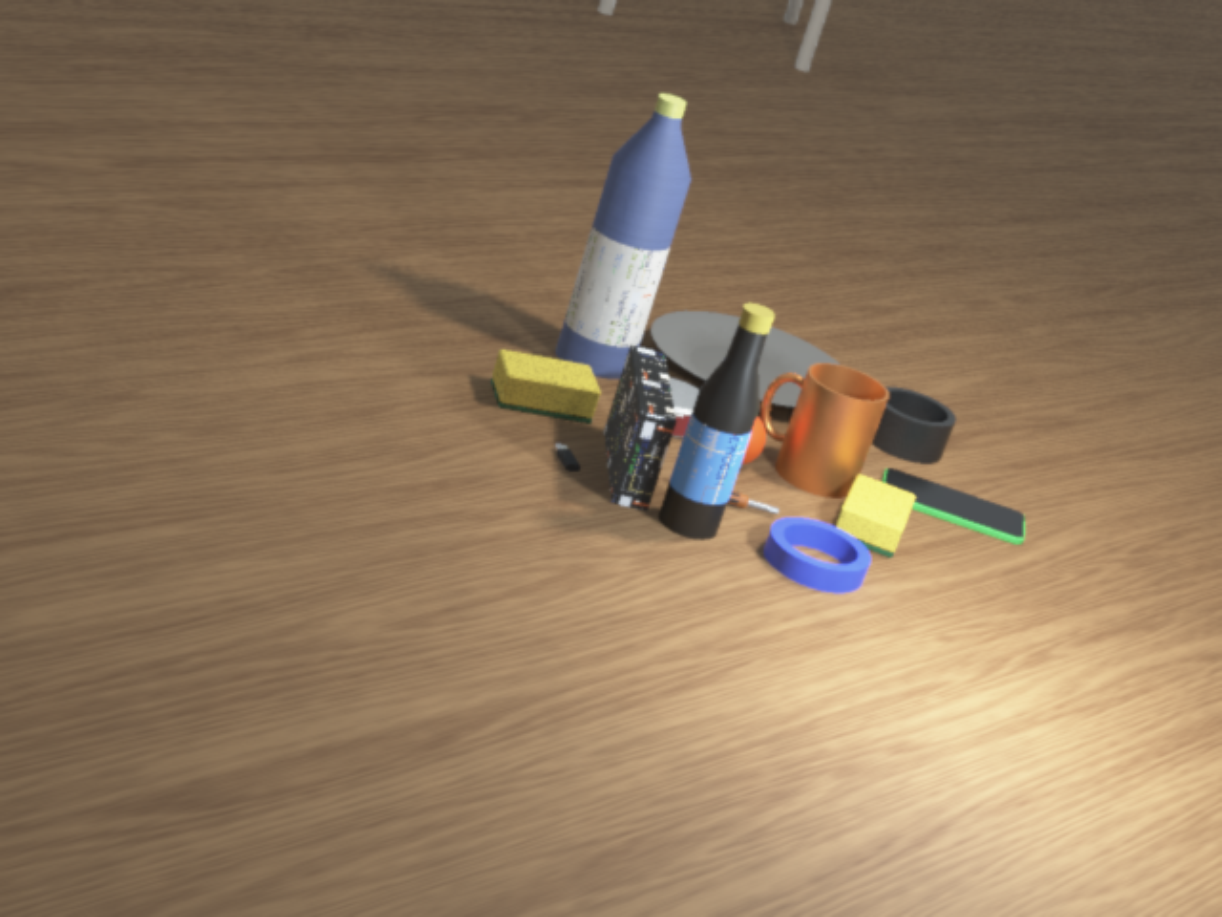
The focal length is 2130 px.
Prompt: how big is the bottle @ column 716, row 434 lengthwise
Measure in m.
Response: 0.24 m.

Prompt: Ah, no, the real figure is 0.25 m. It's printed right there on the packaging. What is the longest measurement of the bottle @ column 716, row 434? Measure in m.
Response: 0.25 m.

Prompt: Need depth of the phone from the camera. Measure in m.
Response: 2.4 m.

